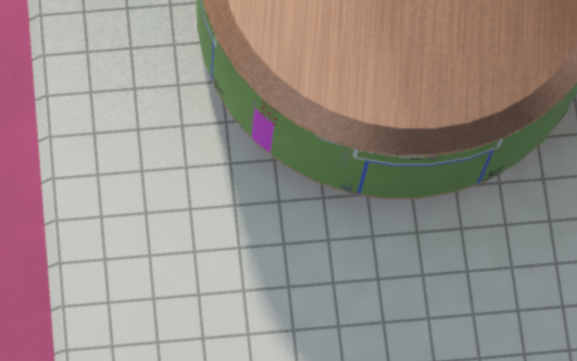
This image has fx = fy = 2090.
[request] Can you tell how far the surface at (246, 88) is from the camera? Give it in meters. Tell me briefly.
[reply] It's 0.417 m away.
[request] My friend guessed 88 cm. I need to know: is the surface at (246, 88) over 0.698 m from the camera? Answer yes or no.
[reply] no
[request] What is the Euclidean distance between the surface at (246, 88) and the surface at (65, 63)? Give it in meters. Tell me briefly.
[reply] Just about 0.049 m.
